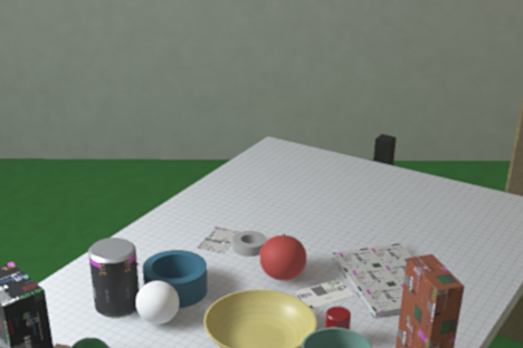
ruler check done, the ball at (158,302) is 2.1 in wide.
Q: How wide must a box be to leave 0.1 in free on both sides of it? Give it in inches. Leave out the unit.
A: 2.3
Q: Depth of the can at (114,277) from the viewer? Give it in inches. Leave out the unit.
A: 41
